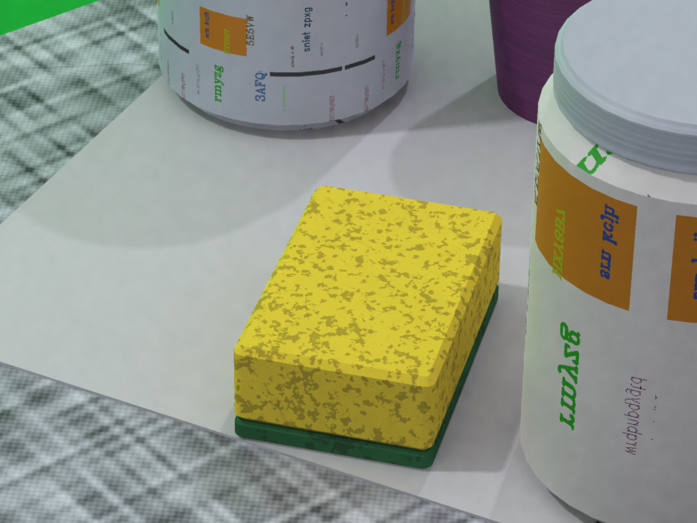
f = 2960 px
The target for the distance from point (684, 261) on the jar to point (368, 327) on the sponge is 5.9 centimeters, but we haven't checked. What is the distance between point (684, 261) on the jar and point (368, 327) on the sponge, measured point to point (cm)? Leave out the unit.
11.8
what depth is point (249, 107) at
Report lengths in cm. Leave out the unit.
97.1
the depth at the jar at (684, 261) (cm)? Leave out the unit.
75.1
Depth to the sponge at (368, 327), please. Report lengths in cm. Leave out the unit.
83.6
